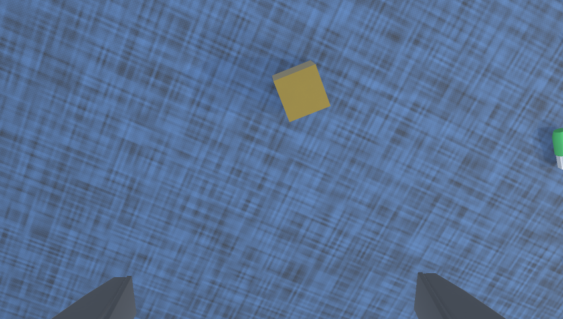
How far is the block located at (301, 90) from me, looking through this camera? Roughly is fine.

About 38 centimetres.

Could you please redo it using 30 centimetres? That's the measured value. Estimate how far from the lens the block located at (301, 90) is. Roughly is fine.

30 centimetres.

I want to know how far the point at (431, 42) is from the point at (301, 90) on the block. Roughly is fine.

About 11 centimetres.

